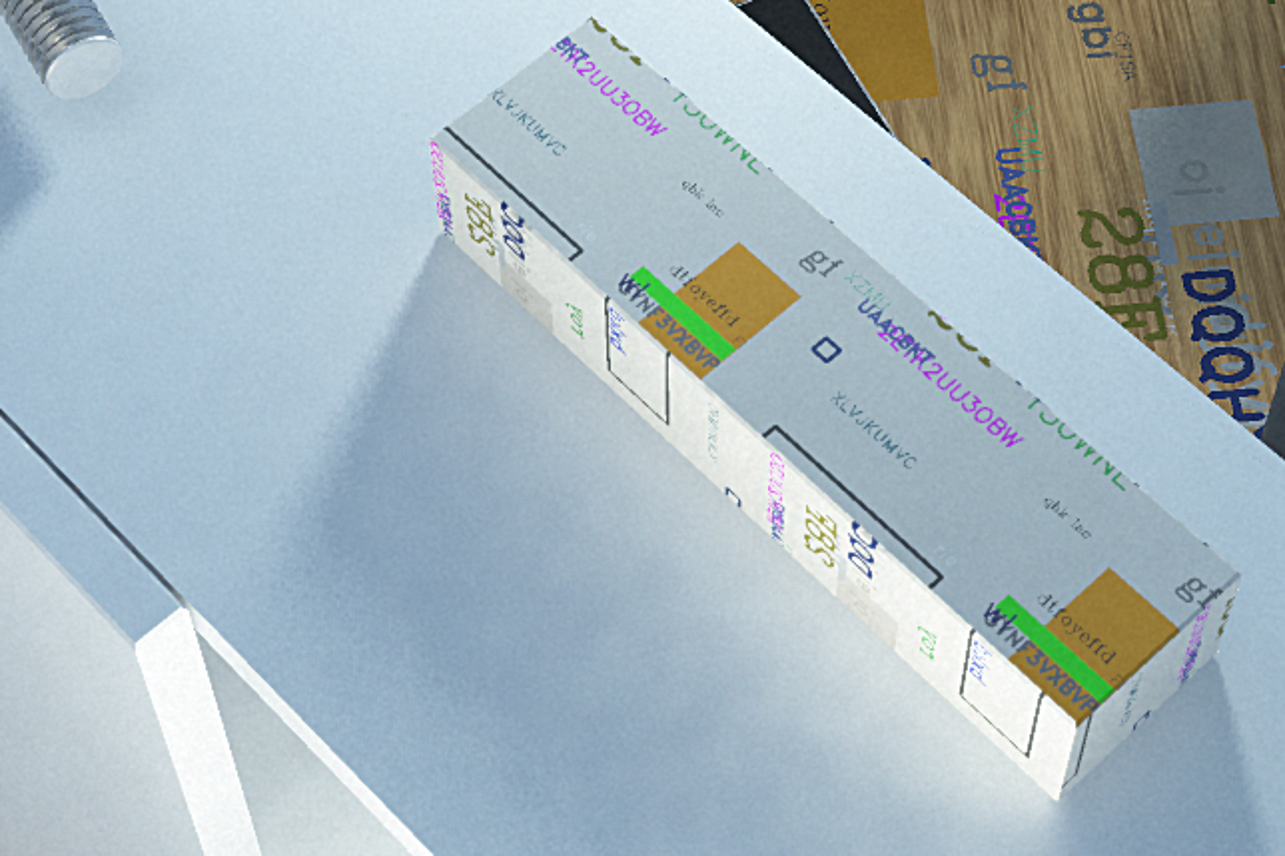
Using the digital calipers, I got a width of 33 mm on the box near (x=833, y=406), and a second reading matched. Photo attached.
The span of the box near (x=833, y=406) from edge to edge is 33 mm.
